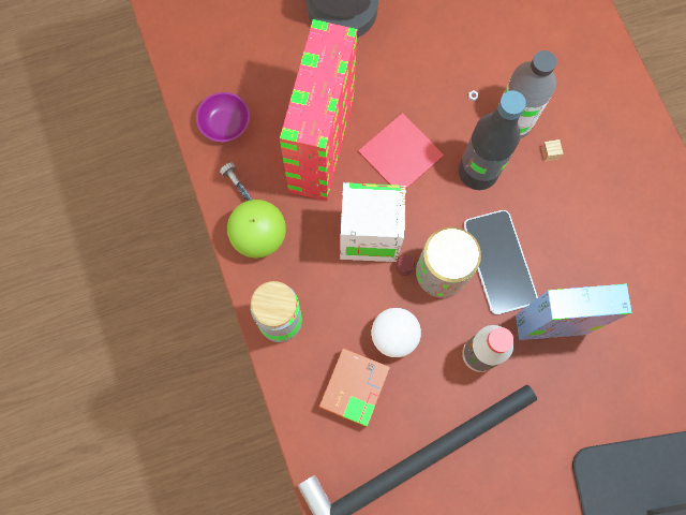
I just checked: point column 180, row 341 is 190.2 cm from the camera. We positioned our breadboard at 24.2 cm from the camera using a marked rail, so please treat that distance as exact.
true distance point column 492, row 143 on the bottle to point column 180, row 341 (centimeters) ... 105.8
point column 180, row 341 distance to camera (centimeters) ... 190.2
